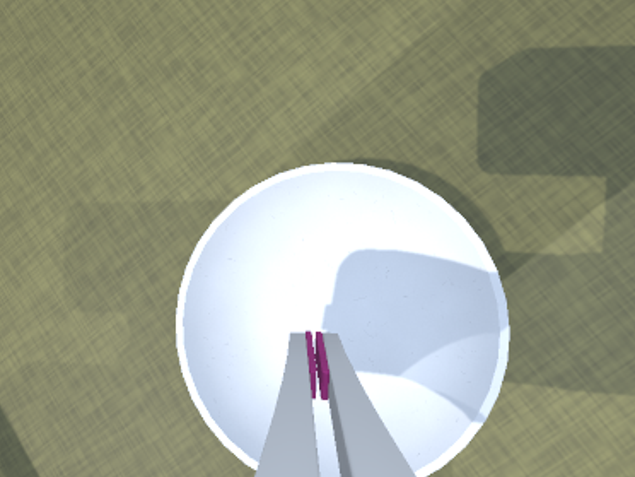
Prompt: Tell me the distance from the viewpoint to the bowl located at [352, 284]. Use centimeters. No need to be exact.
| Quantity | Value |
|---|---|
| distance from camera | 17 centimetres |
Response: 17 centimetres

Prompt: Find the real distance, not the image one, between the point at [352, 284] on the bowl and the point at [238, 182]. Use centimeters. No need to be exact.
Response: approx. 7 centimetres

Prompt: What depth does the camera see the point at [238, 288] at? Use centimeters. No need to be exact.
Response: approx. 17 centimetres

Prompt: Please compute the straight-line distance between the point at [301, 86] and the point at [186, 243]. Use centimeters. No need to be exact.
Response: approx. 9 centimetres

